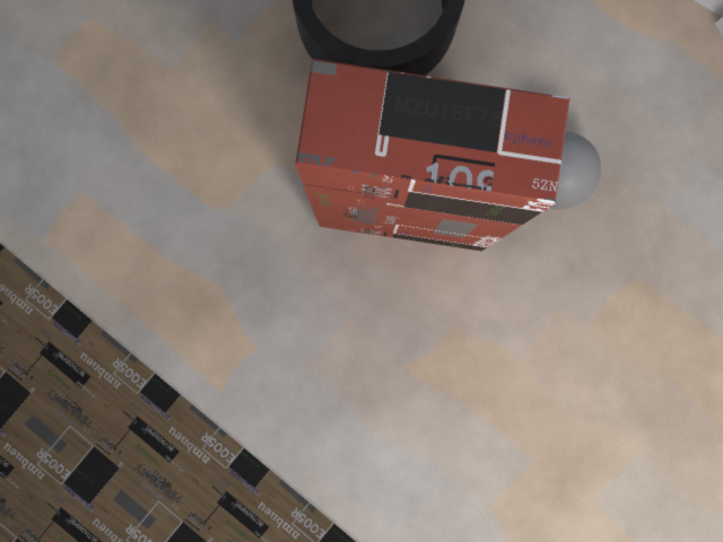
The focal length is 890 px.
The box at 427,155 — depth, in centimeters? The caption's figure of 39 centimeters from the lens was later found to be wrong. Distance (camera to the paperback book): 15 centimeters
31.6

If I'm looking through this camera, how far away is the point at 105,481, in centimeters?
129.2

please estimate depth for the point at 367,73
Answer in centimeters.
31.8

